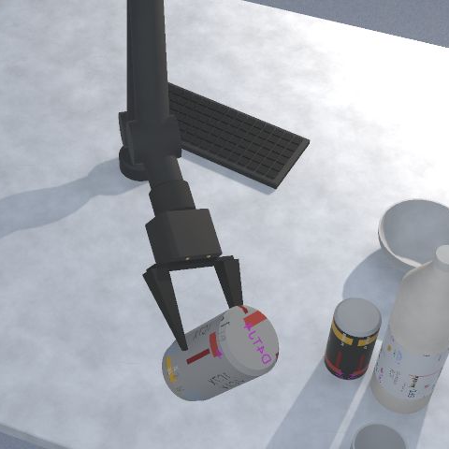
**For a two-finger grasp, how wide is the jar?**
84 millimeters

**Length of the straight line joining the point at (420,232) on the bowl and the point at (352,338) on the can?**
333 millimeters

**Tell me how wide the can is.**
63 millimeters

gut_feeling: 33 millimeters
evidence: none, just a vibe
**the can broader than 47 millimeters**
Yes

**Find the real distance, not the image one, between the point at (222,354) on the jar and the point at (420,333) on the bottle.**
273 millimeters

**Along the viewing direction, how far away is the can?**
1313 millimeters

